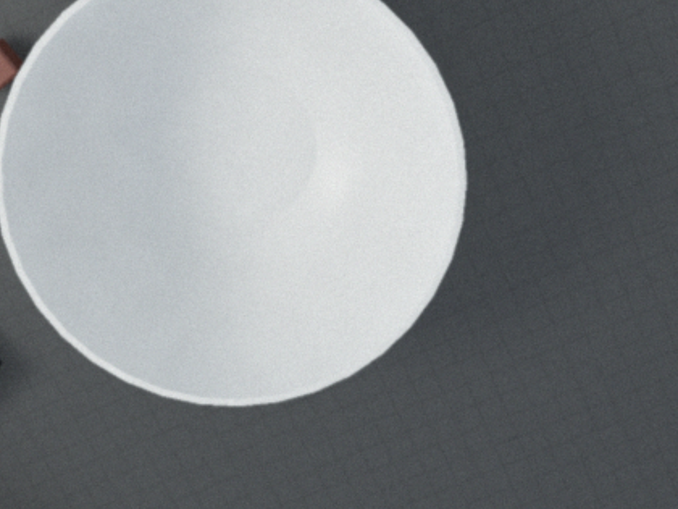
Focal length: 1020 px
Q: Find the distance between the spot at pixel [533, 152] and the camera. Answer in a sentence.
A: The camera depth at the spot at pixel [533, 152] is 51.9 cm.
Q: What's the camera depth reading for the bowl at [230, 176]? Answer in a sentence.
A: The bowl at [230, 176] sits 51 cm from the camera.
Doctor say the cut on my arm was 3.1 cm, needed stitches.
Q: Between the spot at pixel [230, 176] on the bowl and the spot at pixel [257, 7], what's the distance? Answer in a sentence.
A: Taking depth into account, the spot at pixel [230, 176] on the bowl and the spot at pixel [257, 7] are 8.9 cm apart.
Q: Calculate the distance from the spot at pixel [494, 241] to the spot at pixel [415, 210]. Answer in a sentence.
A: A straight line from the spot at pixel [494, 241] to the spot at pixel [415, 210] would be 7.3 cm long.
